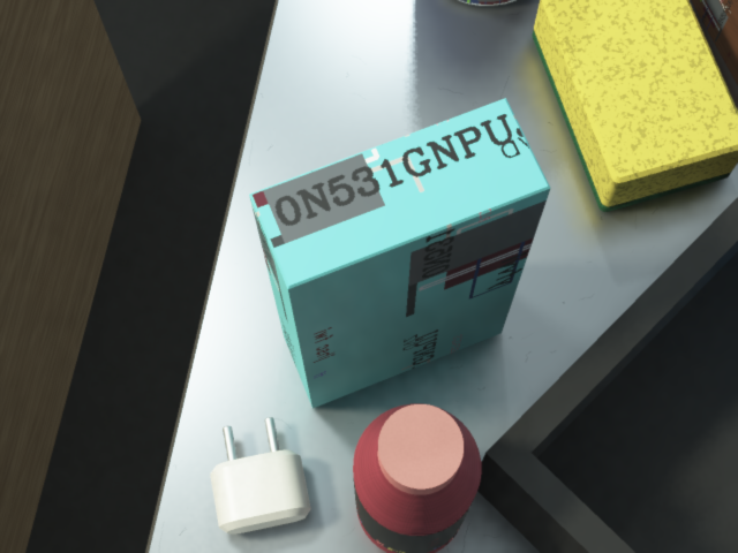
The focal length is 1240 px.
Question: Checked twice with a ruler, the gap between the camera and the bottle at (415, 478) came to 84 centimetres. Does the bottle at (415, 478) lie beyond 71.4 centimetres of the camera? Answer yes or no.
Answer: yes

